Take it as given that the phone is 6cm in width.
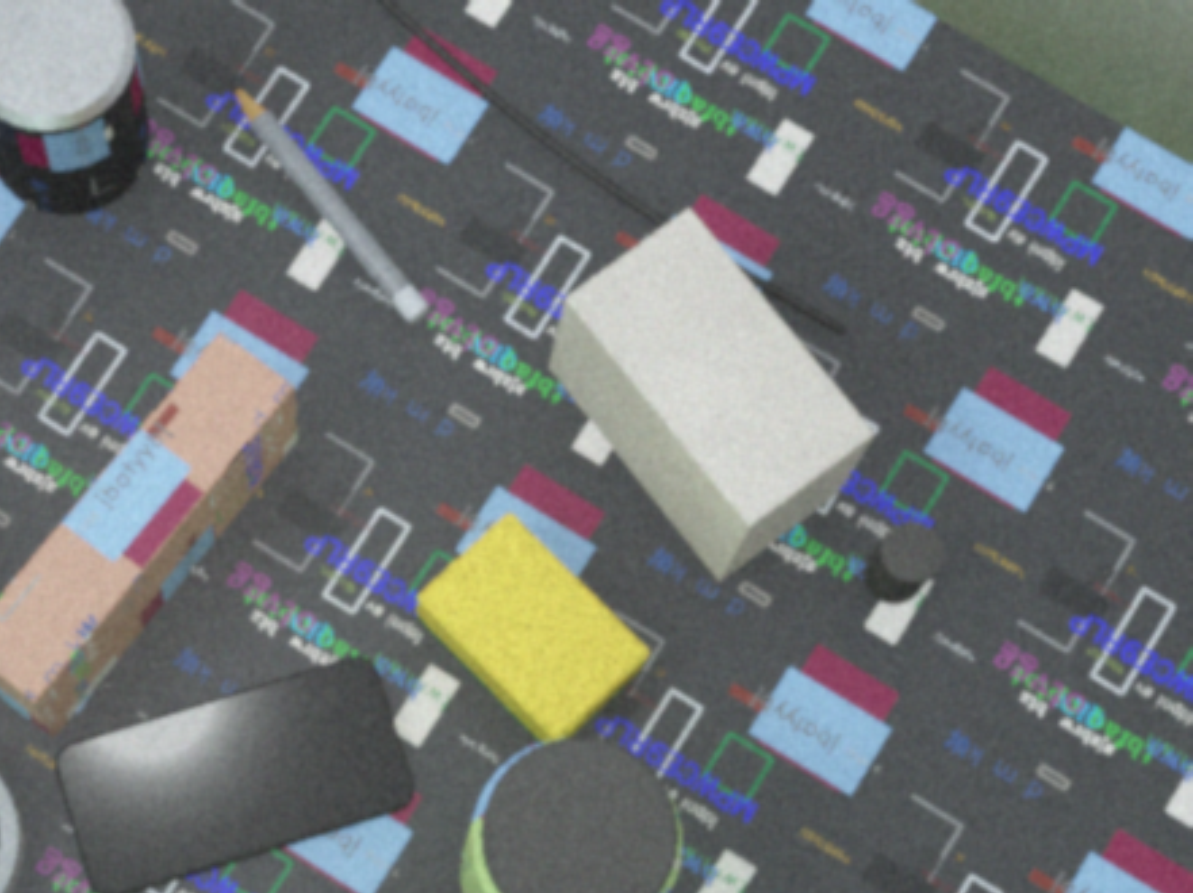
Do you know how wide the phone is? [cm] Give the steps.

Actual span: about 6.0 cm (as stated)
There's nothing to calculate: the width is 6.0 cm.
